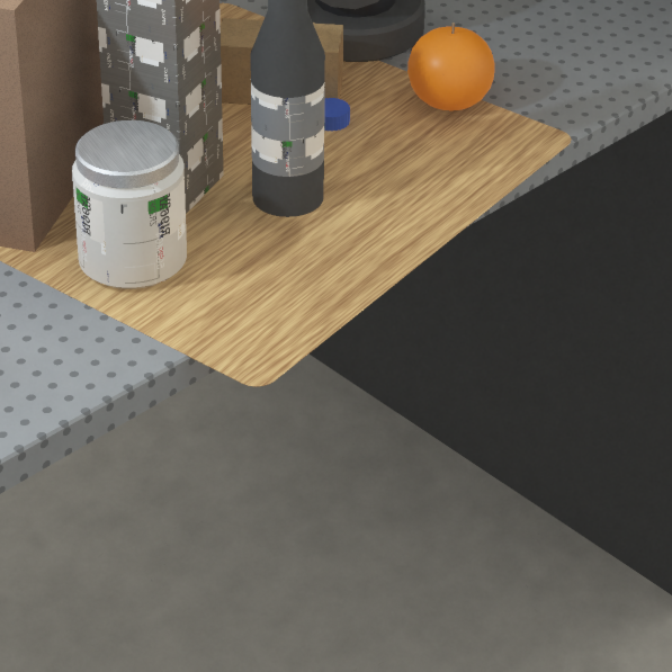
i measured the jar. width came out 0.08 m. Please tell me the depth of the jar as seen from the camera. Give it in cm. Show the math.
Actual span = 8.0 cm (as stated)
Edge pixels: (74, 206), (185, 202)
Apparent span = √((185 - 74)² + (206 - 202)²) = 111 px
Focal length ≈ 1940 px
Depth = focal length × actual span / apparent span = 1940 × 8.0 / 111 = 139.8 cm
